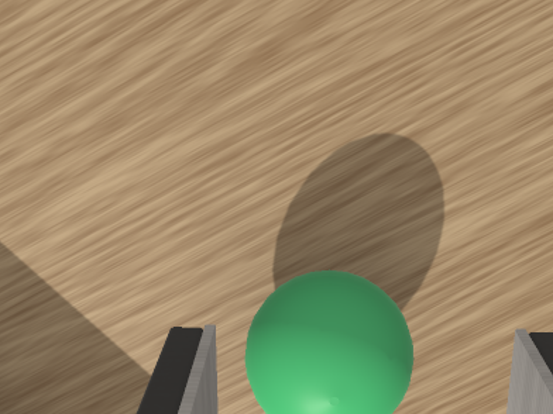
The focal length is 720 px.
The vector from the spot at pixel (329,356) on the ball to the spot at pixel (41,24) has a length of 143 mm.
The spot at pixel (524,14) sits 238 mm from the camera.
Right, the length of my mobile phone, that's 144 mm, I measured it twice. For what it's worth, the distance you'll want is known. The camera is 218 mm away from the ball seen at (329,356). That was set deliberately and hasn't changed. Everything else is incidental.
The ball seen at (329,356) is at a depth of 218 mm.
